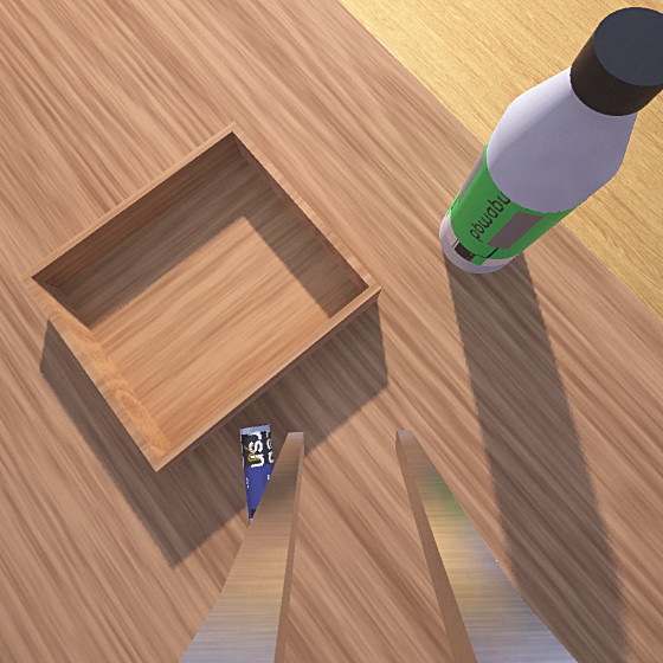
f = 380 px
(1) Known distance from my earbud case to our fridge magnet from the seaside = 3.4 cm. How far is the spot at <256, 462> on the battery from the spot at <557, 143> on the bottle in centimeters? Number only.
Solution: 21.4
